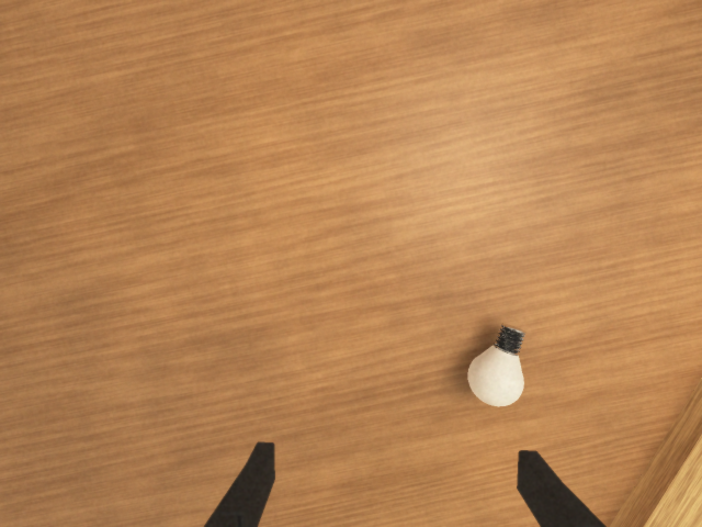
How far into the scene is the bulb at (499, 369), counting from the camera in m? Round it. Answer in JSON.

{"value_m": 0.18}

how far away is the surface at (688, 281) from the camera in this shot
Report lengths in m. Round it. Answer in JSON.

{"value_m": 0.2}

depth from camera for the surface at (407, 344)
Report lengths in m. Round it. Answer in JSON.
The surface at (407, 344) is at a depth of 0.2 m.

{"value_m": 0.2}

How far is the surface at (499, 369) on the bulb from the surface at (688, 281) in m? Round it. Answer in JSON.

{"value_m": 0.13}

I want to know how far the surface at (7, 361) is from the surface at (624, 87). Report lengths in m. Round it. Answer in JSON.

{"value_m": 0.4}

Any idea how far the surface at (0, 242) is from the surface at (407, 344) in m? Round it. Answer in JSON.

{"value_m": 0.25}

